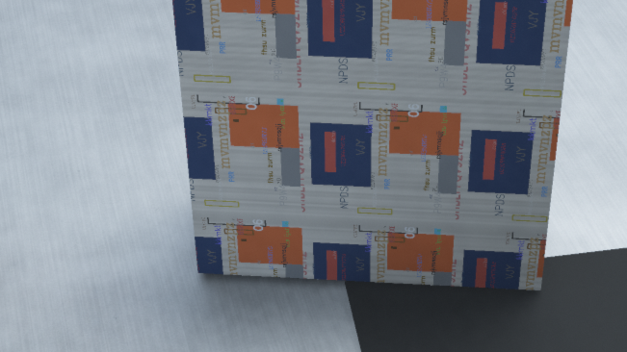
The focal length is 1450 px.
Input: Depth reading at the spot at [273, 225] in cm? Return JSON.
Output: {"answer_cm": 66.1}
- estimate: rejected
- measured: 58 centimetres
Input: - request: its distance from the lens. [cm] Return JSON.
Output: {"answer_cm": 58}
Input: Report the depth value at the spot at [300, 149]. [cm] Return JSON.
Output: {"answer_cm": 55.4}
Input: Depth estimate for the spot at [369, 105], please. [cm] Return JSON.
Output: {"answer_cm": 53.7}
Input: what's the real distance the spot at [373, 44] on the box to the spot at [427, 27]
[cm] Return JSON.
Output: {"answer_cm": 2.1}
